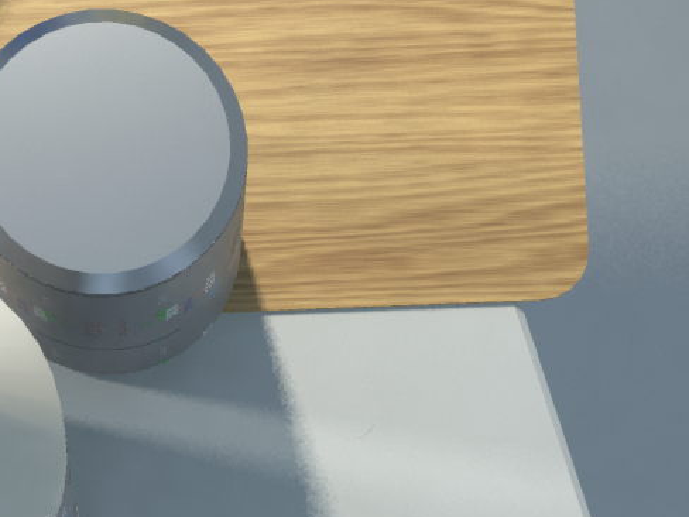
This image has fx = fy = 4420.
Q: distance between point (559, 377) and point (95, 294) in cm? 108.1 cm
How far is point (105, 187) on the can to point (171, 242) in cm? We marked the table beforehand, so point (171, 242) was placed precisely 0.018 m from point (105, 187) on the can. 1.8 cm
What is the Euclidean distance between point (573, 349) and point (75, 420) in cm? 89.6 cm
